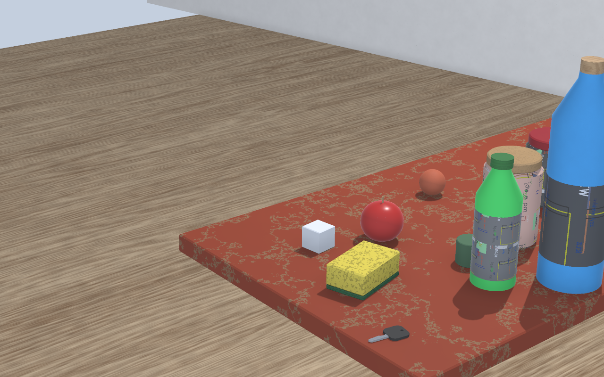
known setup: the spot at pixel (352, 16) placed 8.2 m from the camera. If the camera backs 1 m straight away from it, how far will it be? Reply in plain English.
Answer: That would be 9.2 m.
